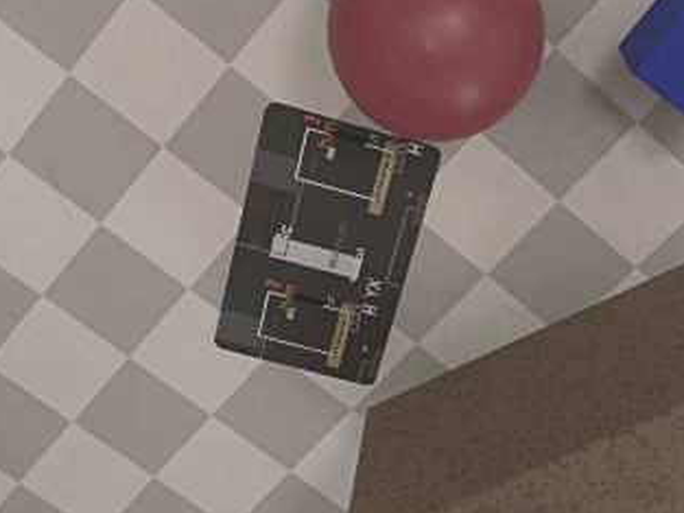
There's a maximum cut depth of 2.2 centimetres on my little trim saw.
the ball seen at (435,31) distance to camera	25.1 centimetres
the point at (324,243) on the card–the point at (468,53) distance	10.2 centimetres
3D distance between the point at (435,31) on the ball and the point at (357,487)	13.9 centimetres
